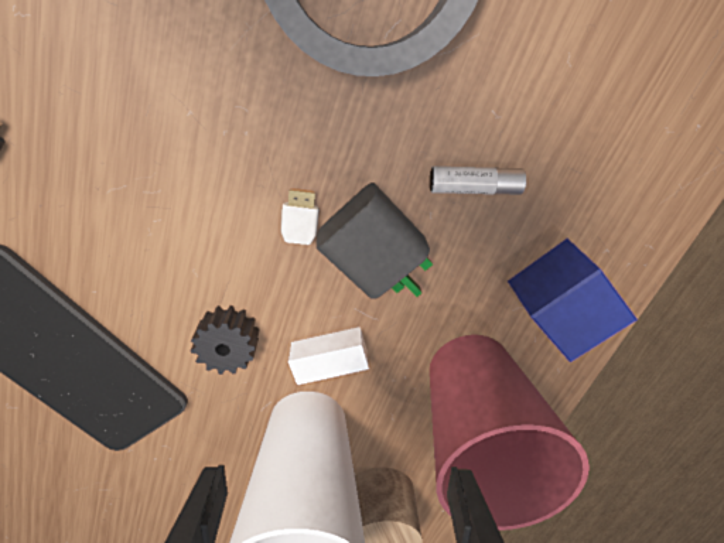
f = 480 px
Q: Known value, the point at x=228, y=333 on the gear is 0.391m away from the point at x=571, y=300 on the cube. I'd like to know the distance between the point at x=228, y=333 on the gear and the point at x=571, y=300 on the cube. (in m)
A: 0.391m
